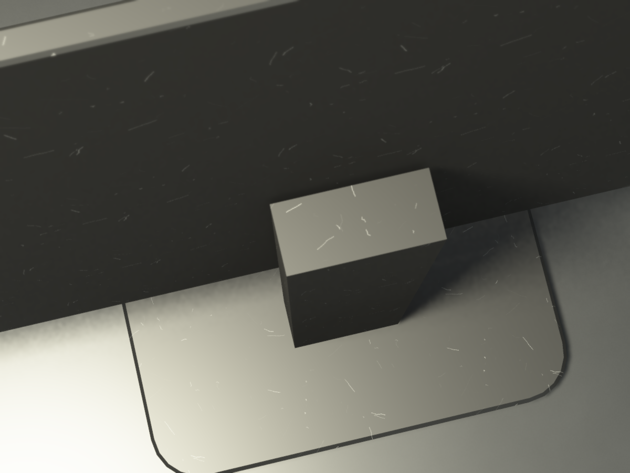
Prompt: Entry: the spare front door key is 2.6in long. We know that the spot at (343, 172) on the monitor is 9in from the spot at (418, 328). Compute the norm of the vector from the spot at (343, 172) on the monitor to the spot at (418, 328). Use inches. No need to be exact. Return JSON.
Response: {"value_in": 9}

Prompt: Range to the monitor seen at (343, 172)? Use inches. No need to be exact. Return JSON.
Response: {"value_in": 14}

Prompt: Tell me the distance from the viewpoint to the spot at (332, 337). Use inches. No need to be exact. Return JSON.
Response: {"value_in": 23}

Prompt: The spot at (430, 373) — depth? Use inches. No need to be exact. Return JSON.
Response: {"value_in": 23}

